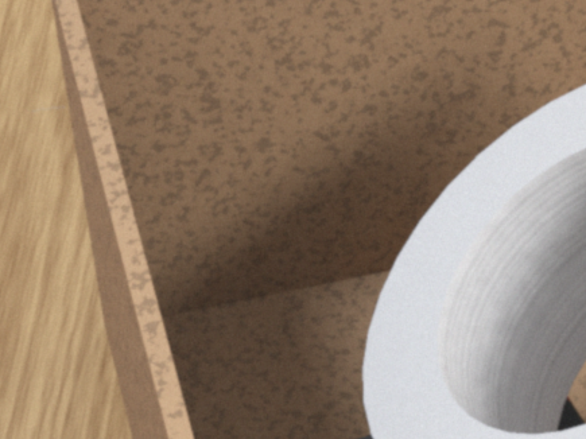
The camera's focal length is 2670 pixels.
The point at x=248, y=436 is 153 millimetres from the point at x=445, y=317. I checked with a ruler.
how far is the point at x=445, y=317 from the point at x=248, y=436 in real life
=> 153 millimetres
